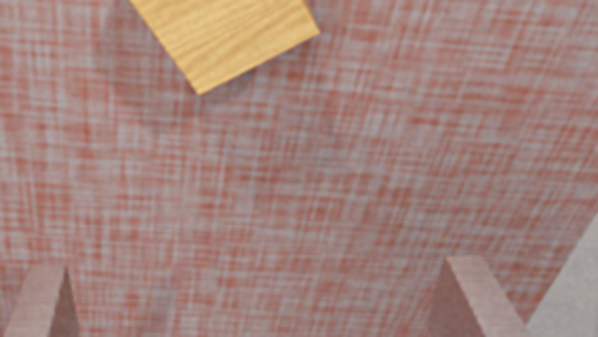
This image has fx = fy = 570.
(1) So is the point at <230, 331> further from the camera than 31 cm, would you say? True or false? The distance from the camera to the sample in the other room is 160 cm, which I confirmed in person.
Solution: True
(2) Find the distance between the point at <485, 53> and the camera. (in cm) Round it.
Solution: 27
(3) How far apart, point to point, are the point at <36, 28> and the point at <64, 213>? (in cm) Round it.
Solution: 11
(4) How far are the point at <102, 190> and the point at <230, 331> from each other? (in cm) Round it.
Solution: 14
